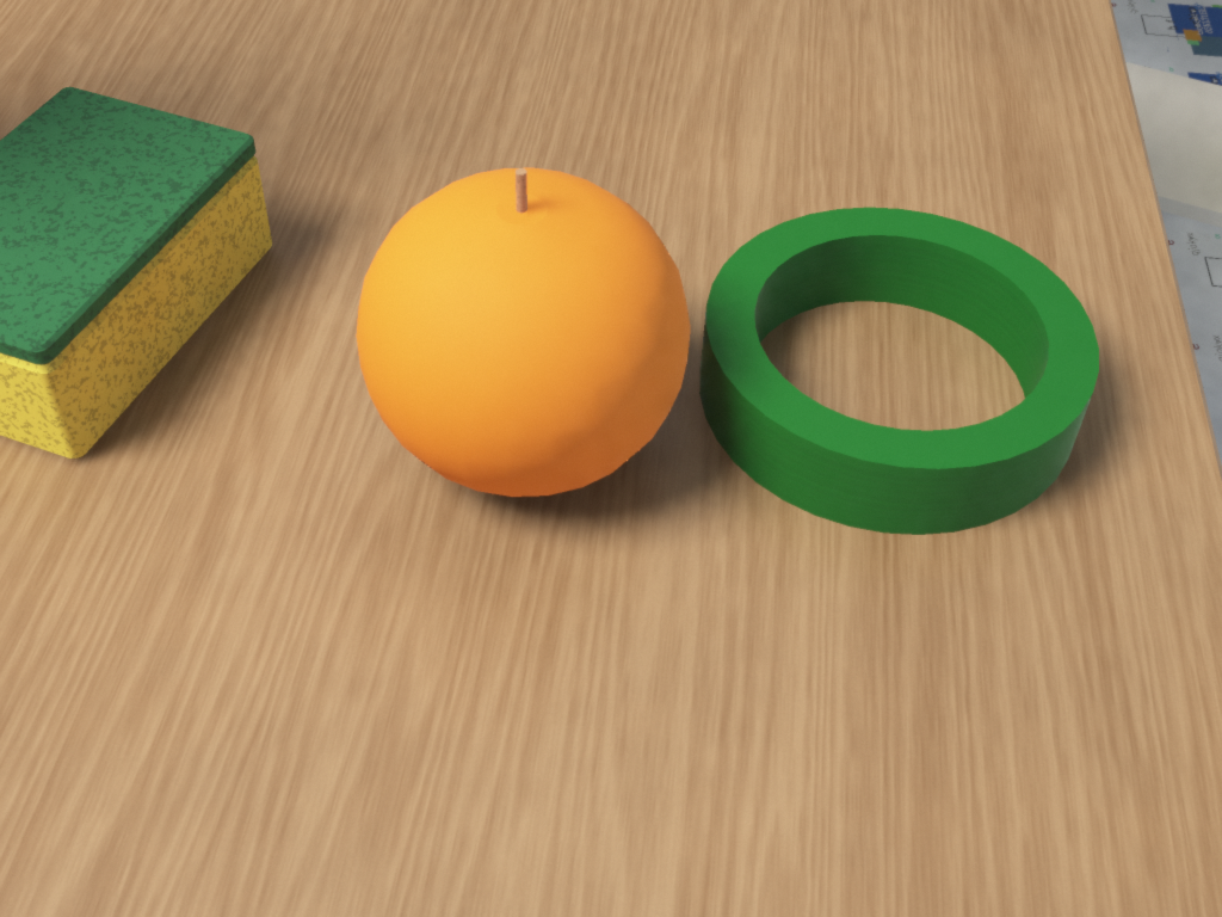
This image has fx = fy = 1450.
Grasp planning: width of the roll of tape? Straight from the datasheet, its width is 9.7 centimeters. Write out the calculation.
Physical span = 9.7 cm (from the question)
No estimate is needed, so the answer is 9.7 cm.
